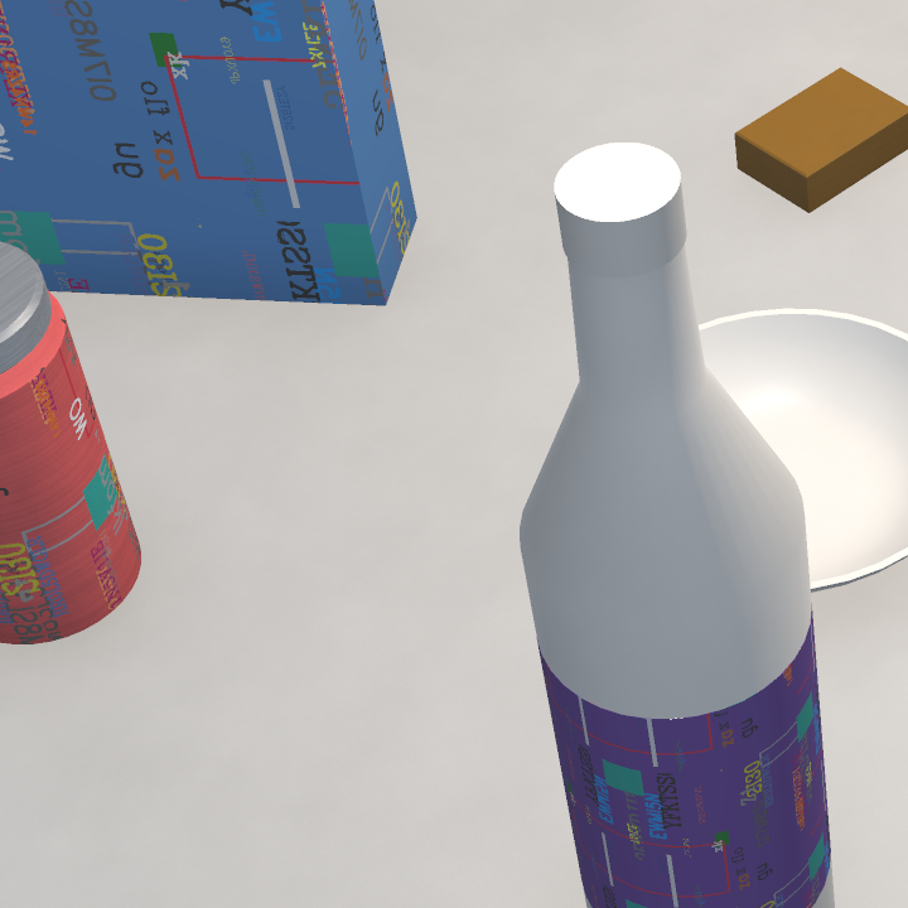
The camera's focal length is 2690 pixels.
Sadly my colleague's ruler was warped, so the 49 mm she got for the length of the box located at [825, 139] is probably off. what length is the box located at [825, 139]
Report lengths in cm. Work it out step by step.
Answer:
Depth ≈ 110.6 cm
Edge pixels: (760, 181), (890, 96)
Size in pixels = √((890 − 760)² + (181 − 96)²) = 155 px
Physical size = depth × size in pixels ÷ focal length = 110.6 × 155 ÷ 2690 = 6.4 cm
